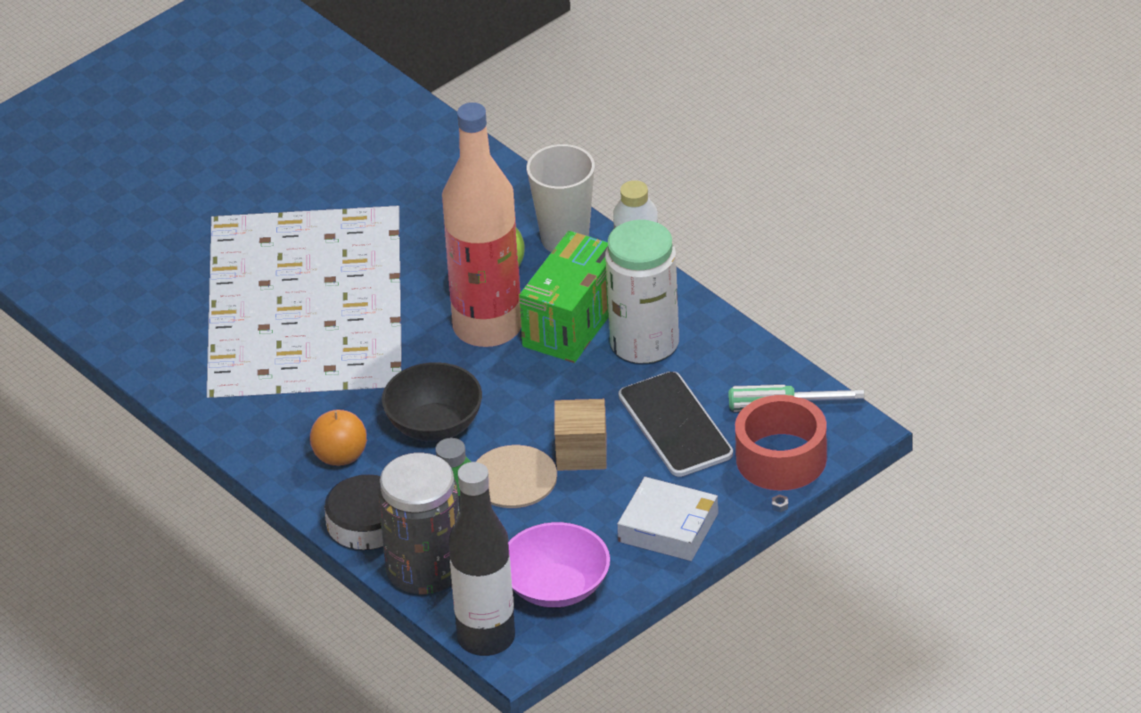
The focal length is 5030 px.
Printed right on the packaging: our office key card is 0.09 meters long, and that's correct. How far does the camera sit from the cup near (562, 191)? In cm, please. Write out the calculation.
Real span ~ 9.8 cm
Edge pixels: (556, 144), (573, 231)
Span in the image = sqrt((573 - 556)**2 + (231 - 144)**2) = 89 px
Distance = focal length * real span / span in the image = 5030 * 9.8 / 89 = 553.9 cm
